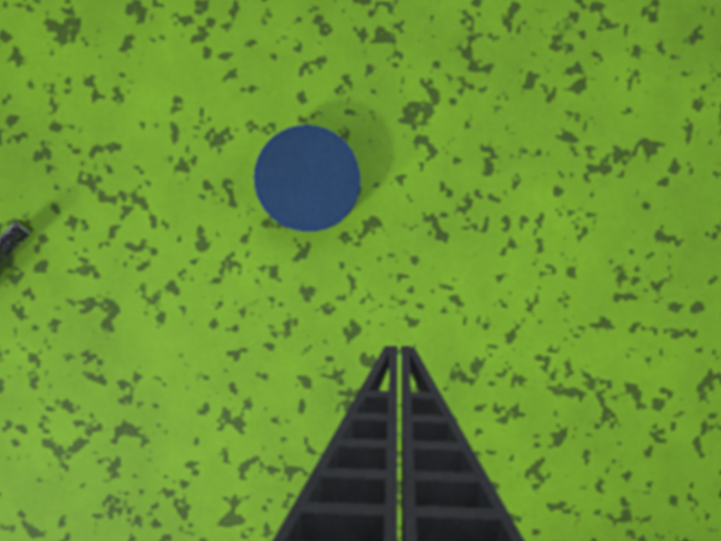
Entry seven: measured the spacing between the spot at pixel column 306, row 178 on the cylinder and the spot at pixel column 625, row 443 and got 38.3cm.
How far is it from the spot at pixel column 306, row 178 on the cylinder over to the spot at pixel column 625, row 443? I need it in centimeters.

38.3cm

